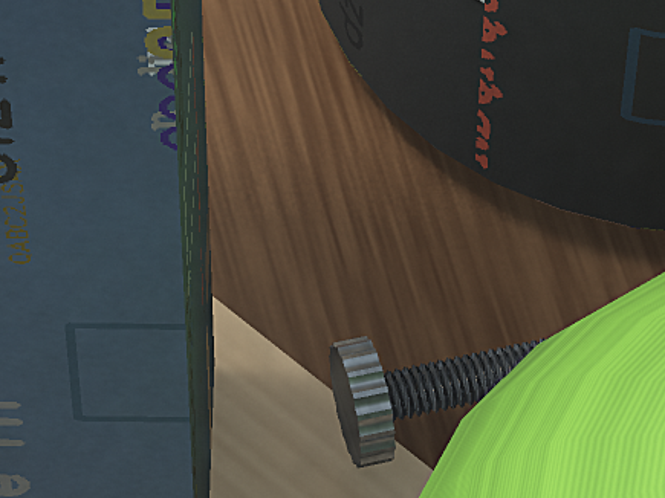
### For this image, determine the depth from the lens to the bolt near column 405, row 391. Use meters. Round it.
0.34 m

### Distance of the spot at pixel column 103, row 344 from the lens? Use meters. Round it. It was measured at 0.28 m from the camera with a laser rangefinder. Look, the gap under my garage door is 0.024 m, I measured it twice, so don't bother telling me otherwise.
0.28 m

